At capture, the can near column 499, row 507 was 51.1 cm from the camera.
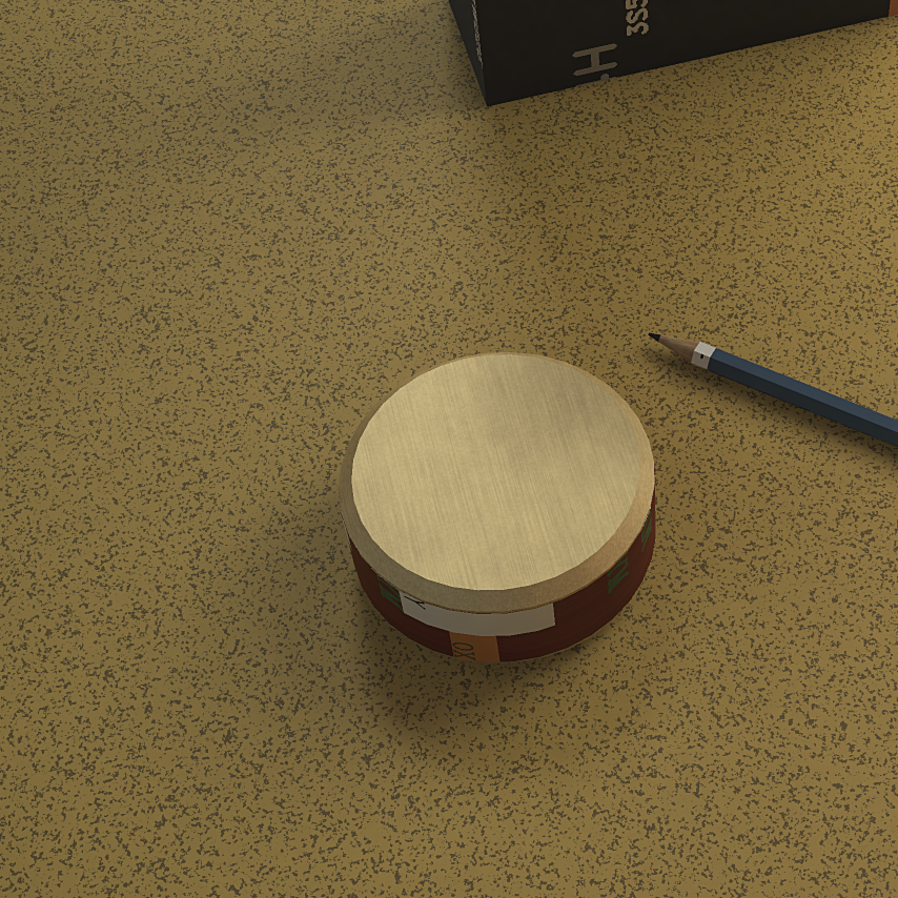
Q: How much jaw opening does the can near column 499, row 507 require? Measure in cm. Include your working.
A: Distance from the camera ≈ 51.1 cm (as stated)
Edges: (341, 511), (654, 504)
Size in the image = √((654 − 341)² + (511 − 504)²) = 313 px
Focal length ≈ 1930 px
True size = distance from the camera × size in the image ÷ focal length = 51.1 × 313 ÷ 1930 = 8.3 cm
